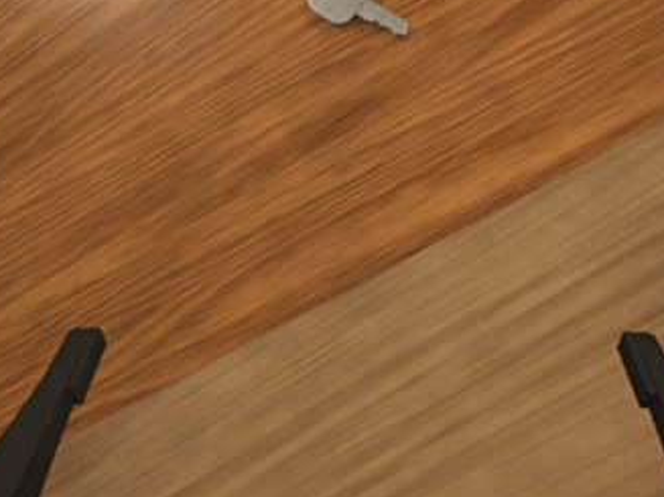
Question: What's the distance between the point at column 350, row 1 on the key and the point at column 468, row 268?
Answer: 5 in

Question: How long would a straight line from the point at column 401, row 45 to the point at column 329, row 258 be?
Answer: 3.8 in

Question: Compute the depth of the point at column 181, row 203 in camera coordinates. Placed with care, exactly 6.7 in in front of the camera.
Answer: 6.7 in

